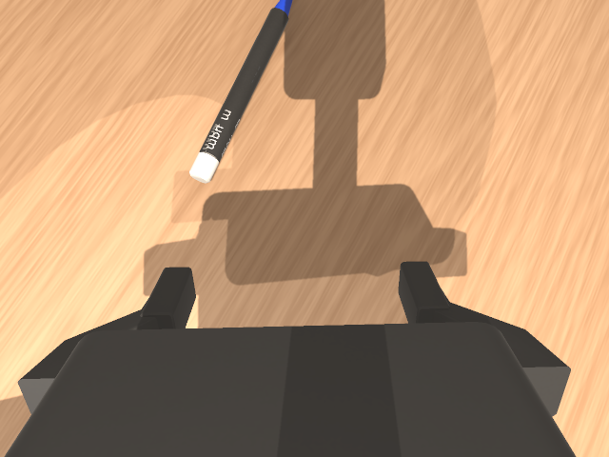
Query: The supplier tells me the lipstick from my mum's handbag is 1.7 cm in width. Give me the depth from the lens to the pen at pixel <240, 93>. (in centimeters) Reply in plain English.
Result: The camera sees the pen at pixel <240, 93> at a depth of 20 cm.
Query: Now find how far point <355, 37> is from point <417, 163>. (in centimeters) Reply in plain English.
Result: The Euclidean distance from point <417, 163> to point <355, 37> measures 7.1 cm.
